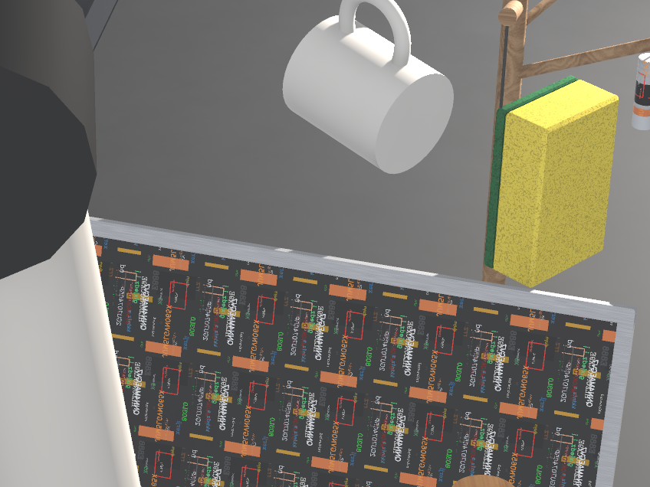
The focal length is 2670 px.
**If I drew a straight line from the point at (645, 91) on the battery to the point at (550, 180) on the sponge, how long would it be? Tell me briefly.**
Roughly 26 cm.

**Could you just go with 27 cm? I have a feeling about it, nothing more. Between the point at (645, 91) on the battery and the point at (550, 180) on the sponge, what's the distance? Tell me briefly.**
approx 26 cm

